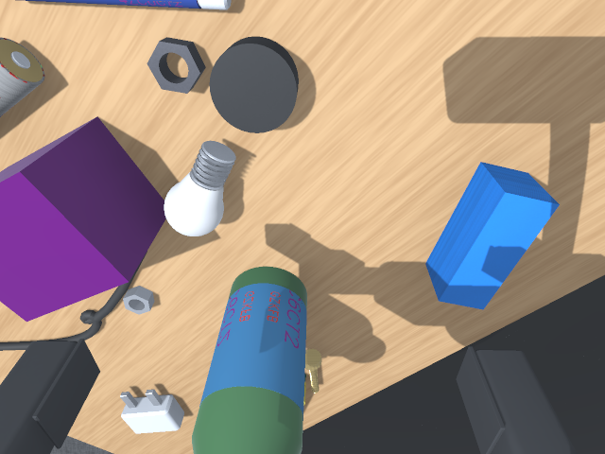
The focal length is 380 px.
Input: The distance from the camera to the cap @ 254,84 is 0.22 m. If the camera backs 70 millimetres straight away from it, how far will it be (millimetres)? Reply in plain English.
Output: That would be 290 millimetres.
